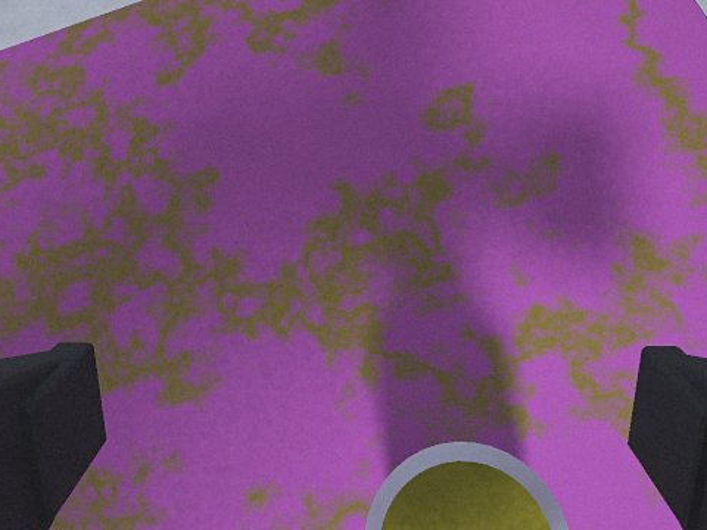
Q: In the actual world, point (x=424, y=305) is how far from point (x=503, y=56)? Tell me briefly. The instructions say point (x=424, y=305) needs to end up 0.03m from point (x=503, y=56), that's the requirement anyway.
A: Straight-line distance, point (x=424, y=305) to point (x=503, y=56): 0.12m.
